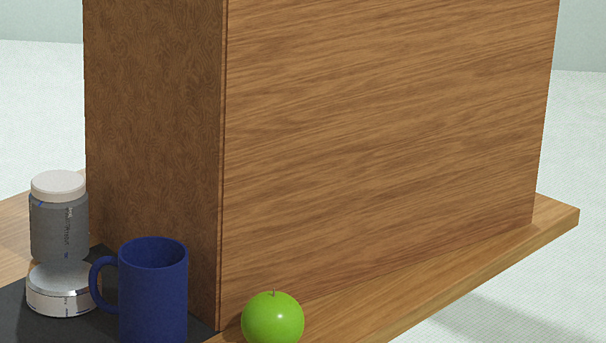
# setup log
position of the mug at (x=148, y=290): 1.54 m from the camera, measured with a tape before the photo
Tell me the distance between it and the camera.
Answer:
1.54 m.
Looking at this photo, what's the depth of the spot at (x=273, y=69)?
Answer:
Roughly 1.53 m.
